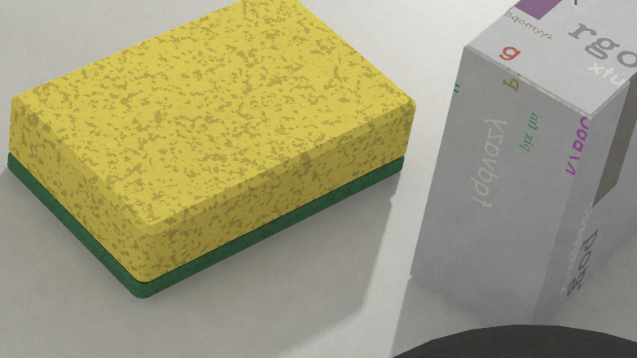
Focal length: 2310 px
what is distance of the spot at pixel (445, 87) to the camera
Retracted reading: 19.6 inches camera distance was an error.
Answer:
29.7 inches.
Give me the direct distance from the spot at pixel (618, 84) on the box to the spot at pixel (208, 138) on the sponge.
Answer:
5 inches.
